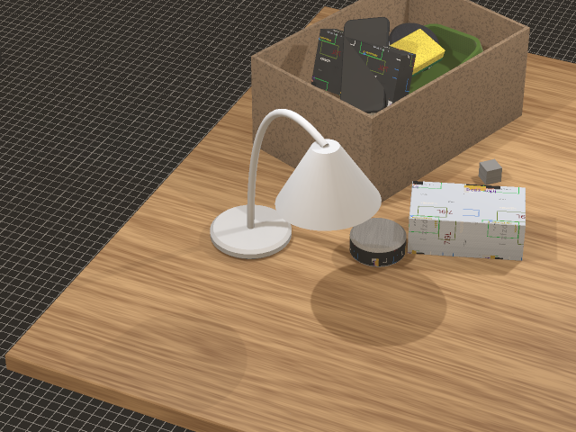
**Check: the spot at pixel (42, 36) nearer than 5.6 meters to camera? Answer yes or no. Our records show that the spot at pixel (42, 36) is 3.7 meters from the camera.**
yes

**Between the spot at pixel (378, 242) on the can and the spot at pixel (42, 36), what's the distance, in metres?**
around 1.8 meters

